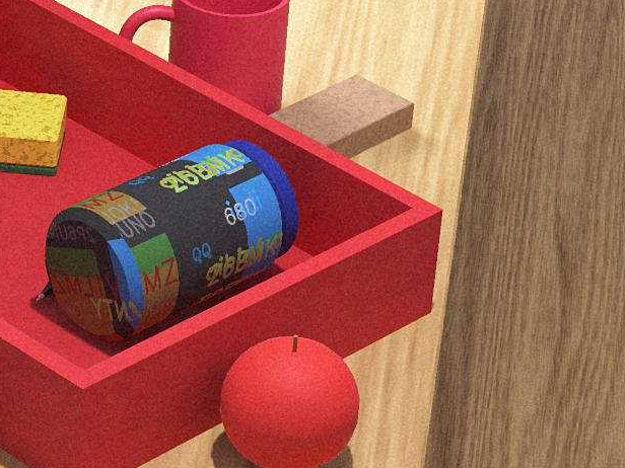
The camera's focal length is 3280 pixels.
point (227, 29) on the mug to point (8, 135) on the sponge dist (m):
0.16
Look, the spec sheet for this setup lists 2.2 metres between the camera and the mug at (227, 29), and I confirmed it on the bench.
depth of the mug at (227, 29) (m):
2.2
